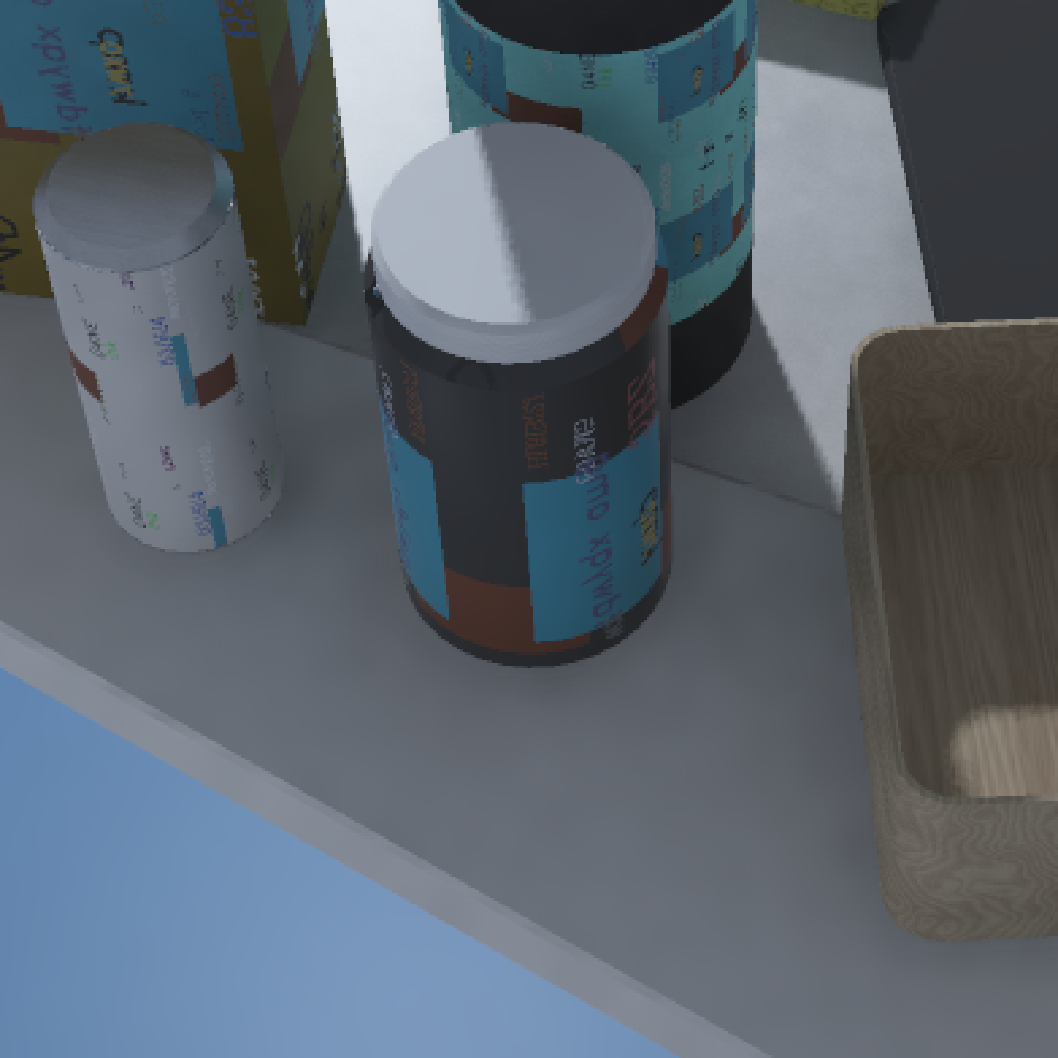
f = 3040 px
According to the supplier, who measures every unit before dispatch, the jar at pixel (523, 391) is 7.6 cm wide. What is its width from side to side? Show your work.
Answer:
Actual size ≈ 7.6 cm, as given
Answer: 7.6 cm
